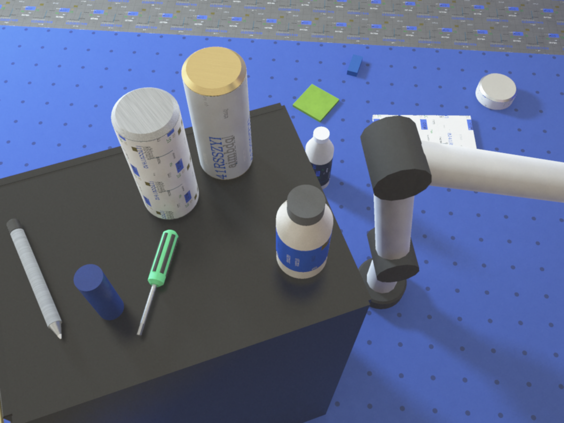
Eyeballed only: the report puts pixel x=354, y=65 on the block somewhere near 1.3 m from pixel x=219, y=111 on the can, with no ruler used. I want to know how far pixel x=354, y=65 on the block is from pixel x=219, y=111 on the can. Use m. around 0.946 m
